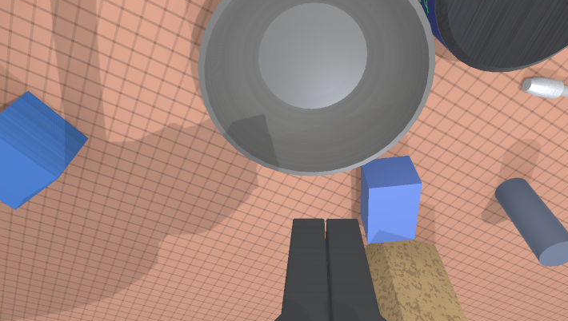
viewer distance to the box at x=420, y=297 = 261 millimeters
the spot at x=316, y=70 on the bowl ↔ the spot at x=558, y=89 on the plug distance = 147 millimeters
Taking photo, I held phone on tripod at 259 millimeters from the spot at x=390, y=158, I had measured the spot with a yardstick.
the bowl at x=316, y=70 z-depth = 218 millimeters
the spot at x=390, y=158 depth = 259 millimeters
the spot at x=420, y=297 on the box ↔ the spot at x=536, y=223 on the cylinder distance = 93 millimeters
